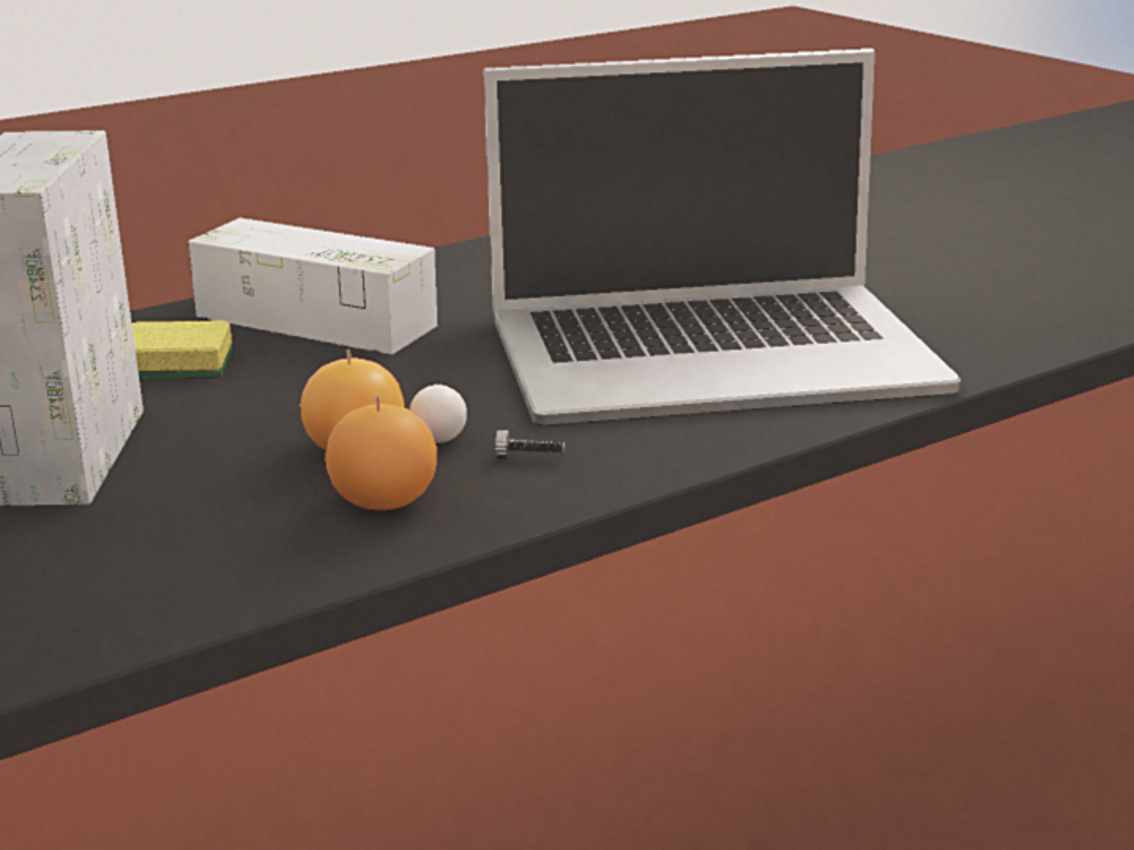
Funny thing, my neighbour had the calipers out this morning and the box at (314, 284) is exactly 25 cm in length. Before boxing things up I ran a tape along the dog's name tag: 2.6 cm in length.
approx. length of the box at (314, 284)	25 cm
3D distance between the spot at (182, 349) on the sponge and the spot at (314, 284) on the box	15 cm
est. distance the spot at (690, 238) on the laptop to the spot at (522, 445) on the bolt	39 cm
